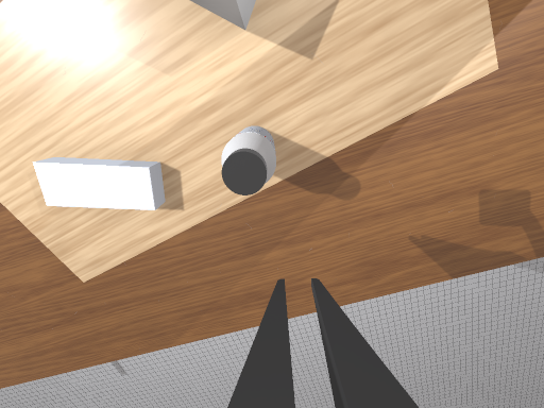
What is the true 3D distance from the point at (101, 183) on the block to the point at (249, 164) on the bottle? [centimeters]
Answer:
20 cm
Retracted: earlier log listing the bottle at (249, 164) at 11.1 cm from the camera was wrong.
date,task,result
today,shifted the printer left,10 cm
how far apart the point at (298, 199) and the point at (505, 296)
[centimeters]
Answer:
147.4 cm
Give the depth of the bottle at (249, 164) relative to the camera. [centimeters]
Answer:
15.6 cm
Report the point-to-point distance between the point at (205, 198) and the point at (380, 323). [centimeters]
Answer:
128.3 cm
